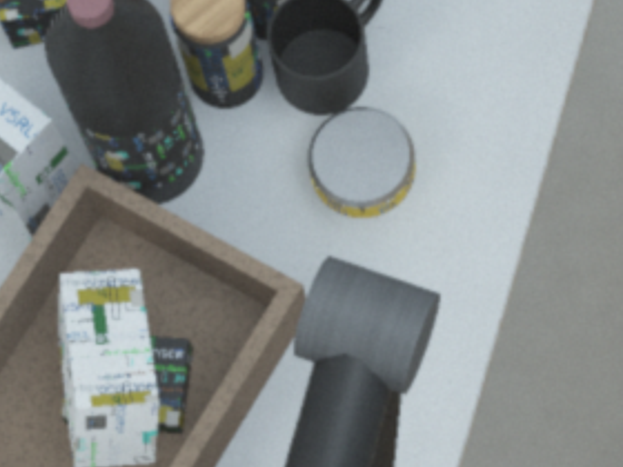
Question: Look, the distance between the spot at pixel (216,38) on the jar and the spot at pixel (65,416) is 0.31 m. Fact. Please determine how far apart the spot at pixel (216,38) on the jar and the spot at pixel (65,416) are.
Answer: 0.31 m.

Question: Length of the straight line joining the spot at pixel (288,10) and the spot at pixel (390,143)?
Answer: 0.13 m.

